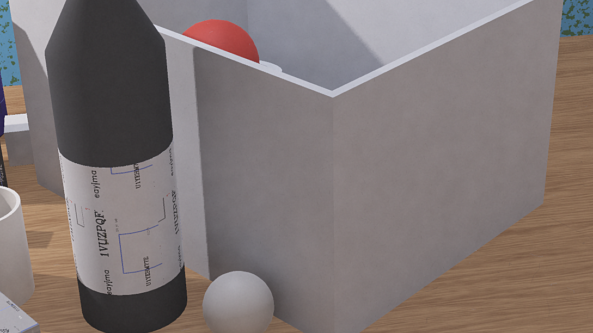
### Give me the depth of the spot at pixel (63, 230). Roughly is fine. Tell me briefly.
Looks like 1.04 m.

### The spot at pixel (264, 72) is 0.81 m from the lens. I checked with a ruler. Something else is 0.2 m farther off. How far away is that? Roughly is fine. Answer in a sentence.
Going by the figure you gave, it's 1.01 m.

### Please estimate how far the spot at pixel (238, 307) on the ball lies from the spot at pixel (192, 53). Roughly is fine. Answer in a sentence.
It comes to 0.2 m.

